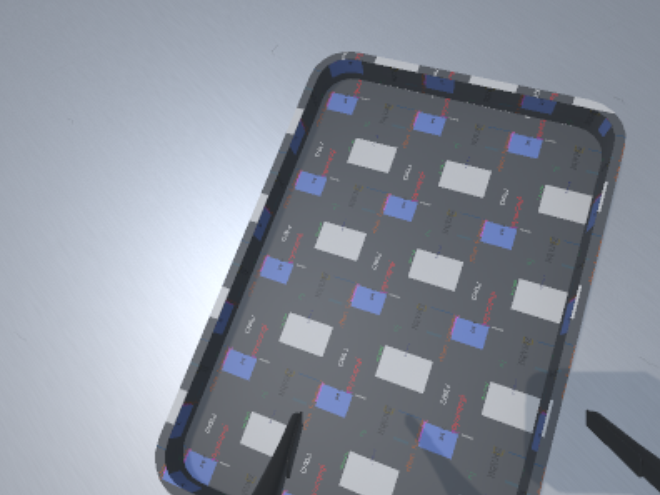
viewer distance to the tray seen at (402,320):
0.233 meters.
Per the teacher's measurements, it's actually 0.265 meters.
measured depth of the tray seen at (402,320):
0.265 meters.
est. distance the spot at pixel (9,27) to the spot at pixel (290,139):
0.273 meters.
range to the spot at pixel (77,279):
0.314 meters.
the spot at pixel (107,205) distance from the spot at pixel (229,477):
0.191 meters.
